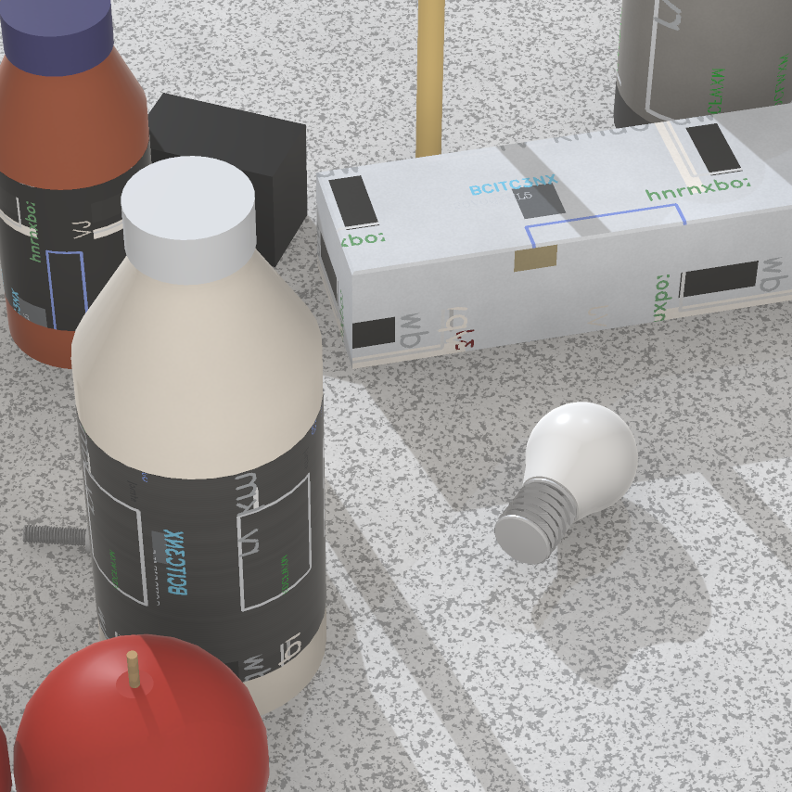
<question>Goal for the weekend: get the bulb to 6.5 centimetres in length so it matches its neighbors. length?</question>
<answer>My estimate is 4.8 centimetres.</answer>
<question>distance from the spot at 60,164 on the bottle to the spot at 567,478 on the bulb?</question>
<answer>That's roughly 16.1 centimetres.</answer>
